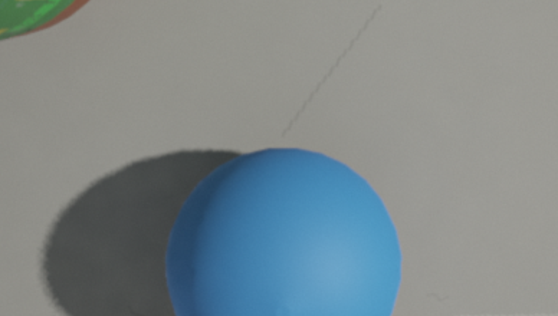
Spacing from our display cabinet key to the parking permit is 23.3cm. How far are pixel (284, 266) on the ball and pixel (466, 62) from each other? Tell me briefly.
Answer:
~7.8cm
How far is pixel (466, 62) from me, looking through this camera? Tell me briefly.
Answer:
Maybe 19cm.
